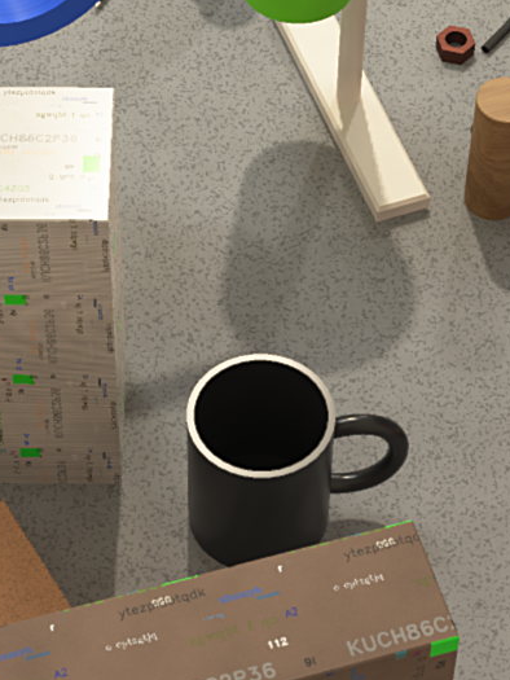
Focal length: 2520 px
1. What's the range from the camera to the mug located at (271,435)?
1227 mm
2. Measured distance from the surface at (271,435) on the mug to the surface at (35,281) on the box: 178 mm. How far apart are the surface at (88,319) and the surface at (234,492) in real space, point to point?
106 mm
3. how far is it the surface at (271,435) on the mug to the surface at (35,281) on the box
178 mm
